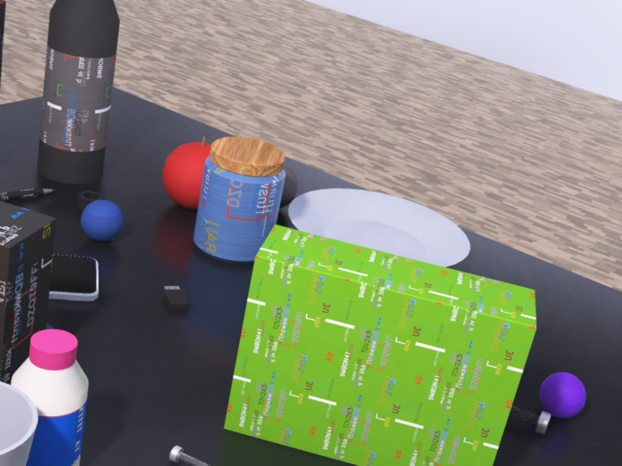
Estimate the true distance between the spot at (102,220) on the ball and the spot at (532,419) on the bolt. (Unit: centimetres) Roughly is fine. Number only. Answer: 46
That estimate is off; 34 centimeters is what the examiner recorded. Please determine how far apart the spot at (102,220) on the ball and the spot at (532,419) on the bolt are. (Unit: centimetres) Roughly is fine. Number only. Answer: 34
